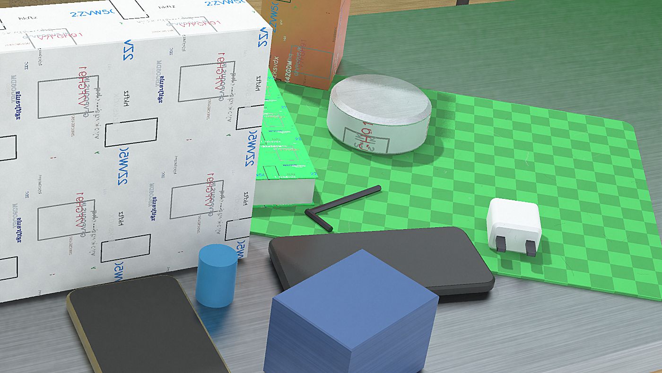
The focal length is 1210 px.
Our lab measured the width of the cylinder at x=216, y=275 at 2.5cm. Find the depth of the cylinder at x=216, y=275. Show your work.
Physical size = 2.5 cm, as given
Edge pixels: (197, 274), (235, 277)
Size in the image = sqrt((235 - 197)^2 + (277 - 274)^2) = 38 px
Distance from the camera = focal length * physical size / size in the image = 1210 * 2.5 / 38 = 79.6 cm
